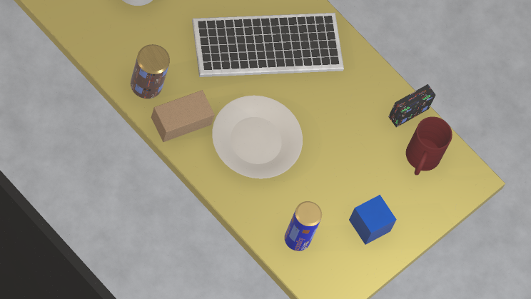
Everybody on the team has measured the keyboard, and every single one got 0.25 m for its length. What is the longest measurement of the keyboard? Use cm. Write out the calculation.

True span = 25.0 cm (from the question)
No estimate is needed, so the answer is 25.0 cm.
